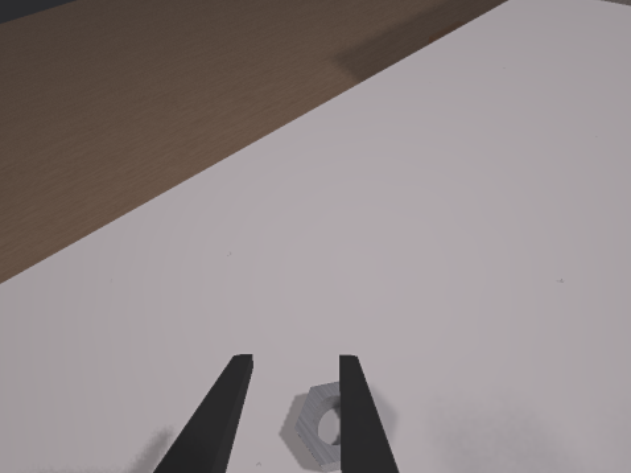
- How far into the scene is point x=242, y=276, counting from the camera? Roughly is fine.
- 29 cm
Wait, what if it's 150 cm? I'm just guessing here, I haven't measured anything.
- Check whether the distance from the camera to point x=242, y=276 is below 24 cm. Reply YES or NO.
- NO
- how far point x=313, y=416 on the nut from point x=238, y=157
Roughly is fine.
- 27 cm
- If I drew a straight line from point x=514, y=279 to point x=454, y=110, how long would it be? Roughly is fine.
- 22 cm
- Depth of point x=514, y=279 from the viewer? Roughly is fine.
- 26 cm
